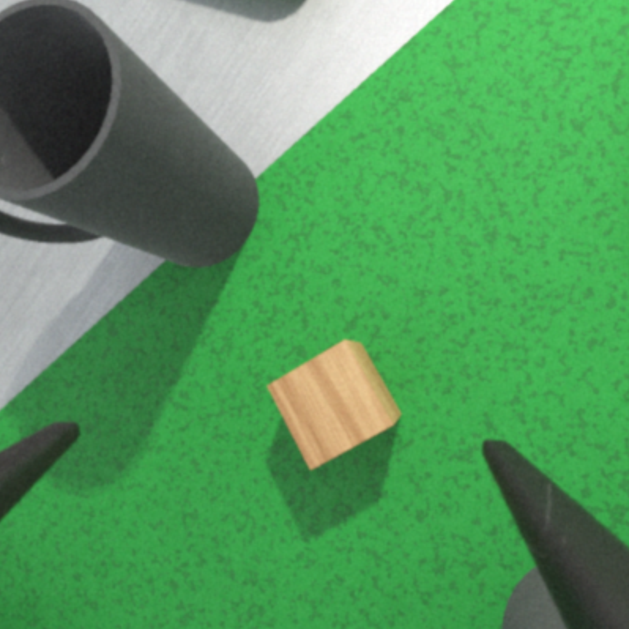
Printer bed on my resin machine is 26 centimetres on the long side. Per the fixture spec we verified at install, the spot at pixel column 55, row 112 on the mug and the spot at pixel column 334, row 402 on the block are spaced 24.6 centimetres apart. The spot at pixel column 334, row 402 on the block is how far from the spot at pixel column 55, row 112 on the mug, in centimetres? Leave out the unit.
24.6
